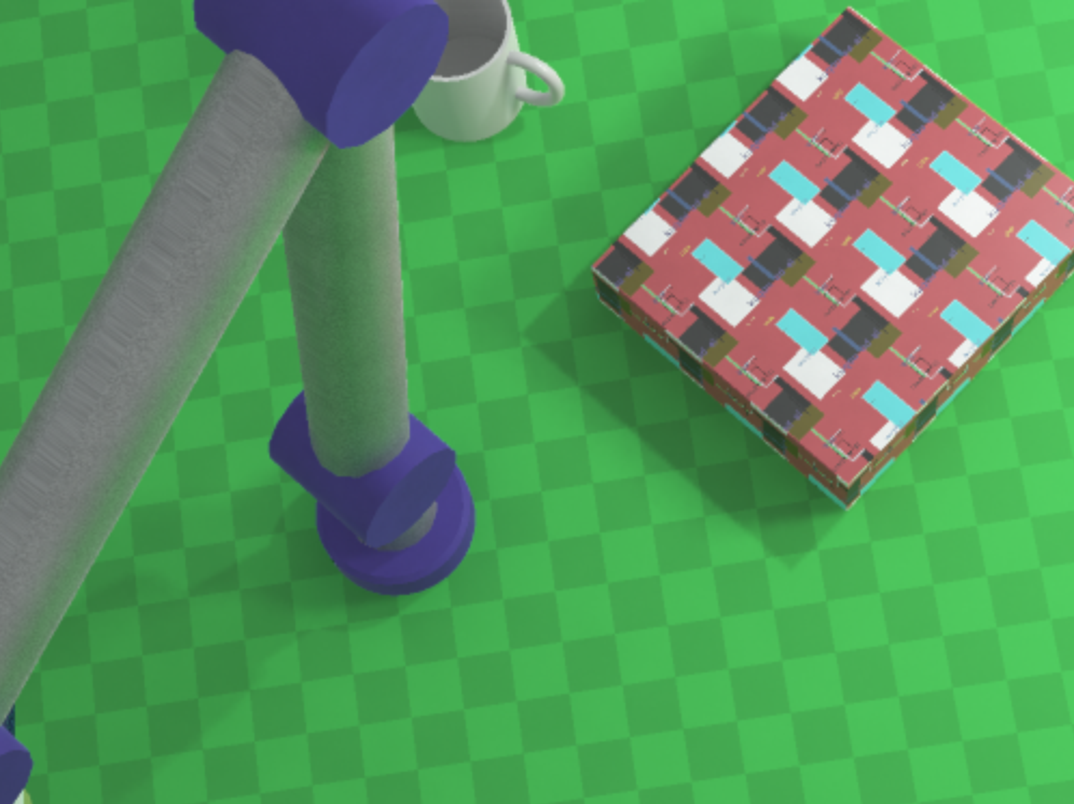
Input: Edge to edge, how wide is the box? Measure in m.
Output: 0.26
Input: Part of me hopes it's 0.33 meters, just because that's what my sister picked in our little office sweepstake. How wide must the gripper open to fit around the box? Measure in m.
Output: 0.26
